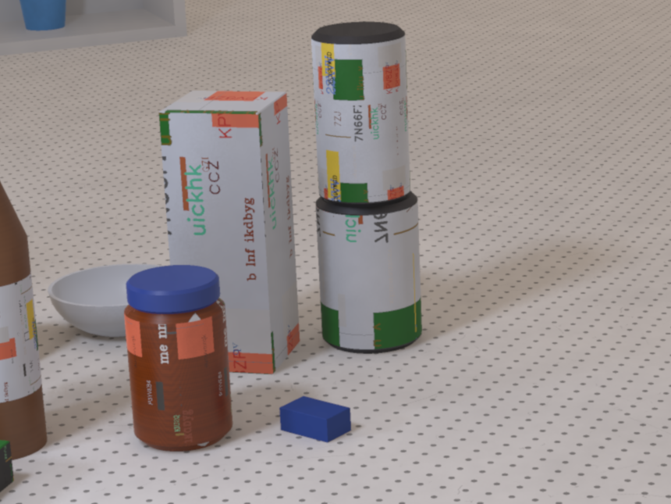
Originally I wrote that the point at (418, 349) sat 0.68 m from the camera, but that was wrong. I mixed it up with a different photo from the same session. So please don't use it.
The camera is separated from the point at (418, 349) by 1.347 m.
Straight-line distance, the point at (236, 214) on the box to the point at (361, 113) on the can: 0.111 m.
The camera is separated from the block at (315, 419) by 1.189 m.
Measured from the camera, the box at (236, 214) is 1.282 m away.
